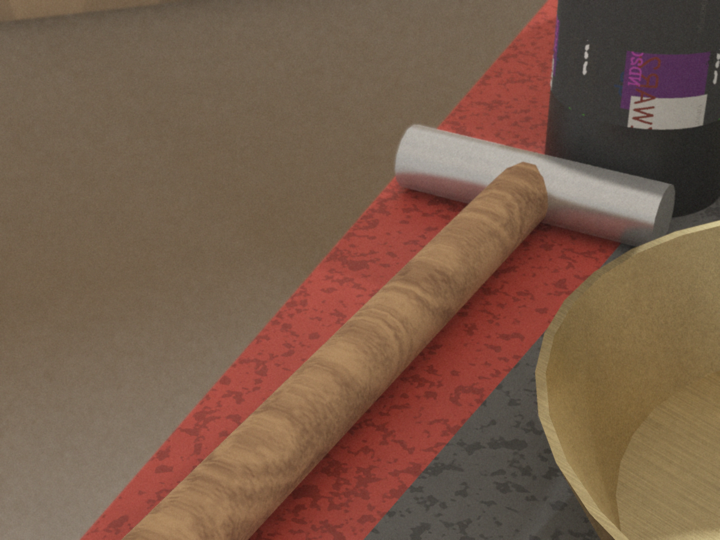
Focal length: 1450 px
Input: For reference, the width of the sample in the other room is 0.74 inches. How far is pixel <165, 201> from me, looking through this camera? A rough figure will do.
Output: About 104 inches.
